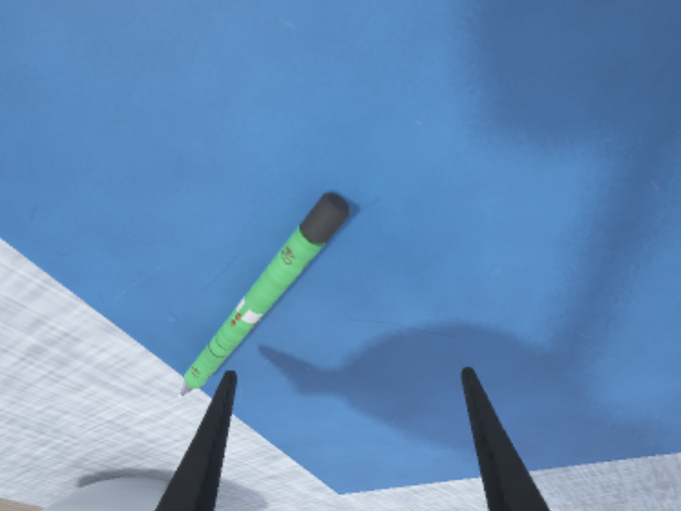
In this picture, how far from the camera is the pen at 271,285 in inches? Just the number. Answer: 4.3
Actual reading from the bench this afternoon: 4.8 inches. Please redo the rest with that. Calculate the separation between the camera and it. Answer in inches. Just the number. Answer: 4.8
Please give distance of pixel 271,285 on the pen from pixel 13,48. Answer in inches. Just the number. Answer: 3.2
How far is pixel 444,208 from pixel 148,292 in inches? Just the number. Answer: 4.2
